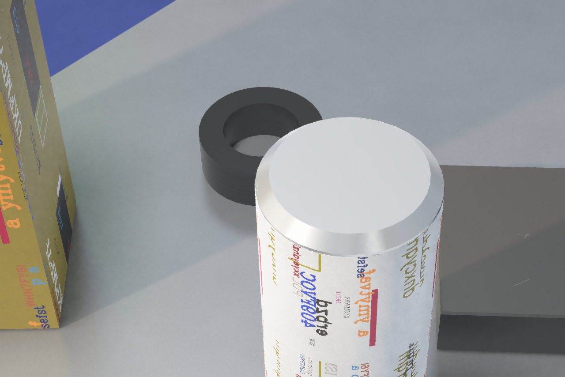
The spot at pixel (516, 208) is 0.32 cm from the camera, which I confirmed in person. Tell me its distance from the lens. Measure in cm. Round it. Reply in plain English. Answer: That 0.32 cm doesn't fit this picture. I'd estimate 49 cm.
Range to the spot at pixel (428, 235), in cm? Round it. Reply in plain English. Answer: 35 cm, roughly.
